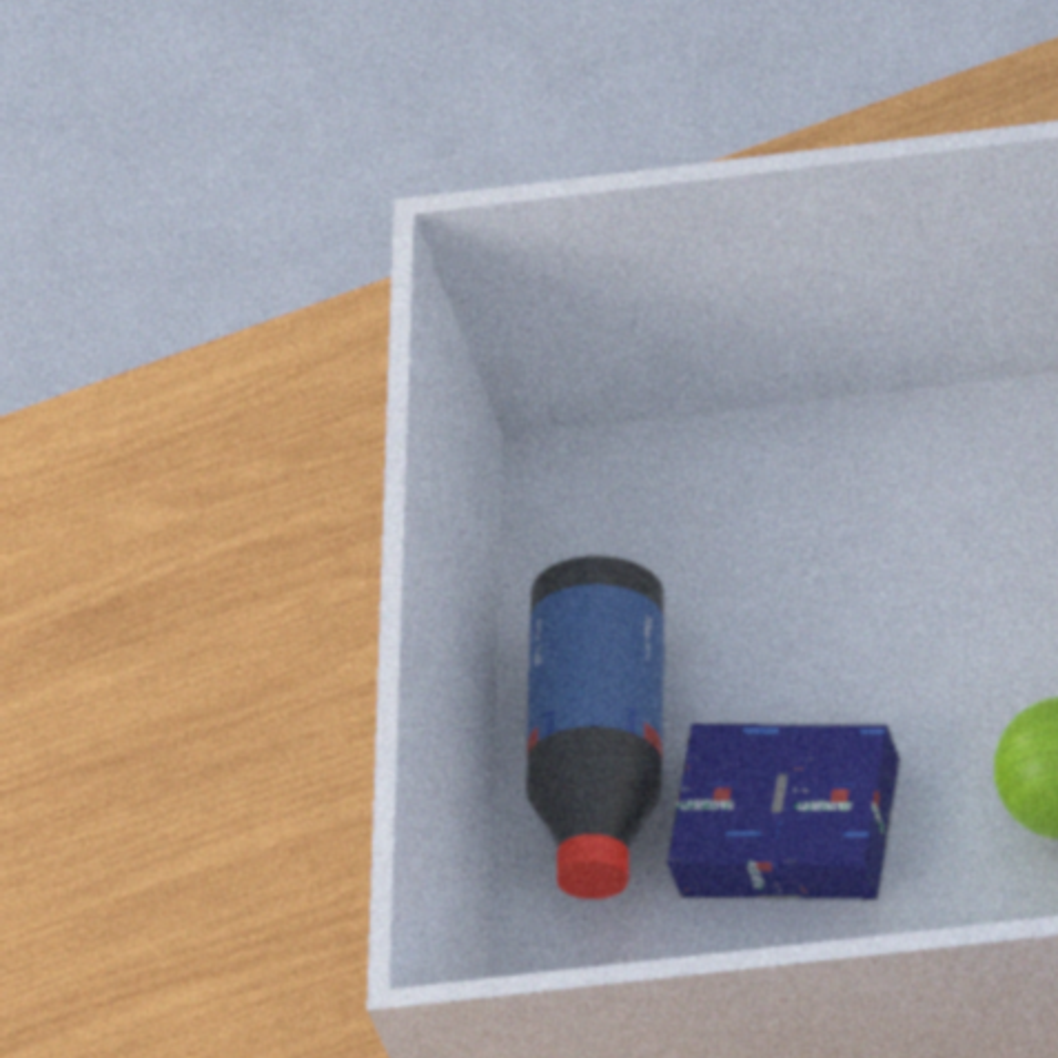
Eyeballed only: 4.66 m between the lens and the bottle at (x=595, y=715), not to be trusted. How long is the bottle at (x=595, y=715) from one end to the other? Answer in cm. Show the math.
Depth: about 413.1 cm
Edge pixels: (592, 899), (597, 555)
Span in the image = sqrt((597 - 592)^2 + (899 - 555)^2) = 344 px
Focal length: about 9840 px
Real span = depth * span in the image / focal length = 413.1 * 344 / 9840 = 14.4 cm
